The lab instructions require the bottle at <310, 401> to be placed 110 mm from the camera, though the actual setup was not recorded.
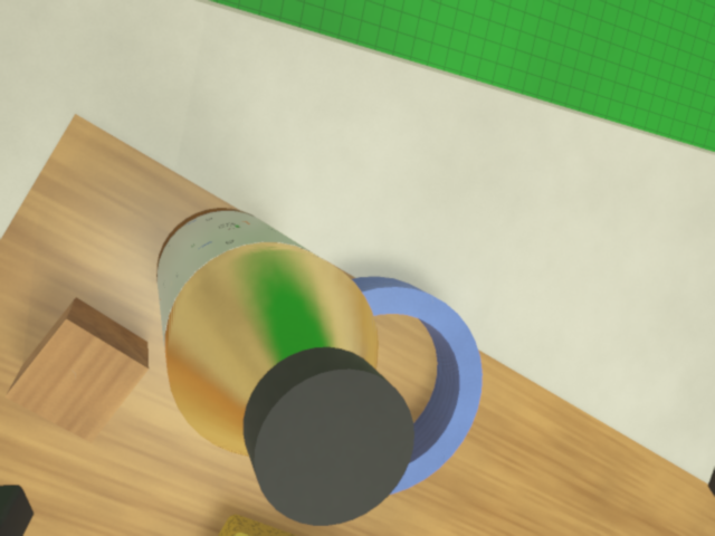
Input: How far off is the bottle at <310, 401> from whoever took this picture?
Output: 107 mm
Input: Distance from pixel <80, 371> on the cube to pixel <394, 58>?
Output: 184 mm
